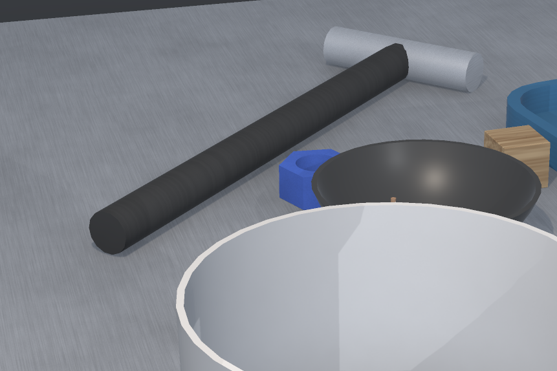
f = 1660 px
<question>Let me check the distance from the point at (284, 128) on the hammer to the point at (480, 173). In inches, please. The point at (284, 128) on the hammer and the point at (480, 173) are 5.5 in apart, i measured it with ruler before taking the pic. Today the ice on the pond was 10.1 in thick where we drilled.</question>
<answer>5.5 in</answer>
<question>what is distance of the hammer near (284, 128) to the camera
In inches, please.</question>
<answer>40.8 in</answer>
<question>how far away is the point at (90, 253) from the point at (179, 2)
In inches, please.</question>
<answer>103.4 in</answer>
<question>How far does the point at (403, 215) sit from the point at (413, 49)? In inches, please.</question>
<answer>16.9 in</answer>
